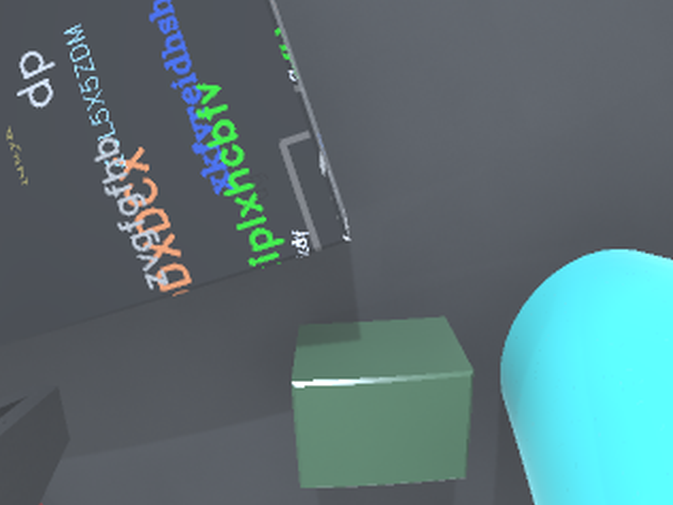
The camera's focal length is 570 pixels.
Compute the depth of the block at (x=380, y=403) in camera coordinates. 101 mm
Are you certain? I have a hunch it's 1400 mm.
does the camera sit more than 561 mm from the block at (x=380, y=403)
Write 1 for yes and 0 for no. 0
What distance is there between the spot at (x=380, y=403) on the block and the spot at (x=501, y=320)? 43 mm
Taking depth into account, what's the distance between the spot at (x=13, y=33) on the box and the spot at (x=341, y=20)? 66 mm
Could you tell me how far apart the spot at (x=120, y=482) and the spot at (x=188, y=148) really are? 101 mm
